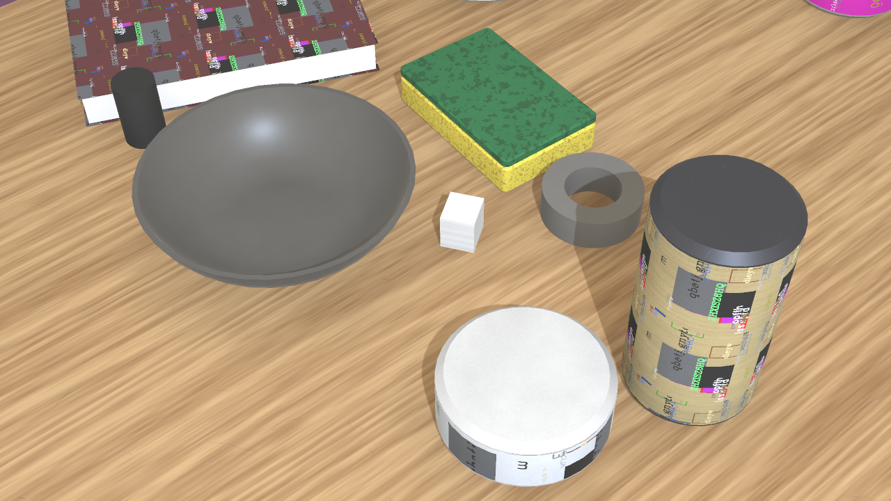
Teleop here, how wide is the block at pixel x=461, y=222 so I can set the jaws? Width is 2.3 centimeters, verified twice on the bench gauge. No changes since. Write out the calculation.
Physical span ≈ 2.3 cm, as given
So the width is 2.3 cm.
